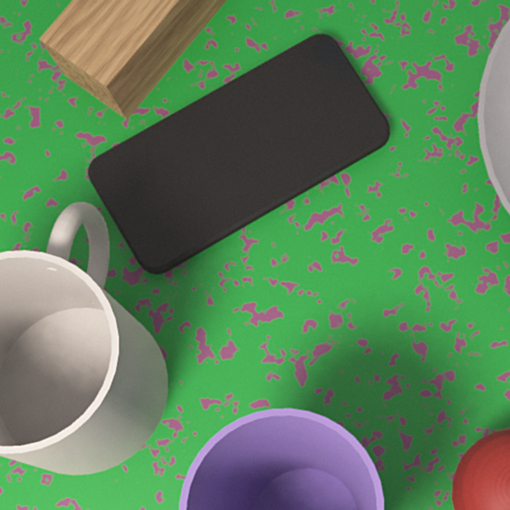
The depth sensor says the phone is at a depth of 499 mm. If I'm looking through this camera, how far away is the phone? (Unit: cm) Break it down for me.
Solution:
Distance = 49.9 cm (your figure)
There's nothing to calculate: the depth is 49.9 cm.
